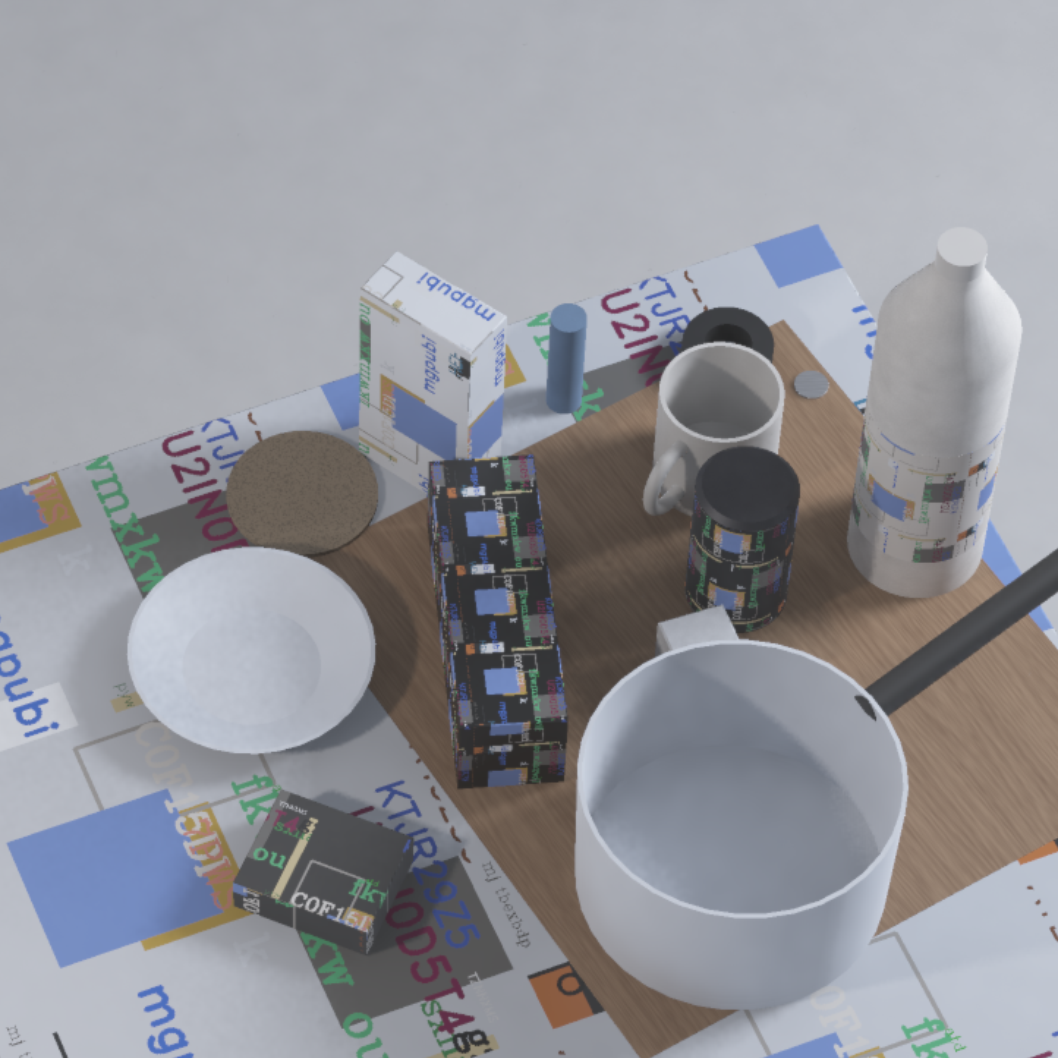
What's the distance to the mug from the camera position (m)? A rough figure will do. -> 3.4 metres
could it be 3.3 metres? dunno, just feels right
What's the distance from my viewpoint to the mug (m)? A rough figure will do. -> 3.4 metres
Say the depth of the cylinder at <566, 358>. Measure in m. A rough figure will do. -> 3.4 metres
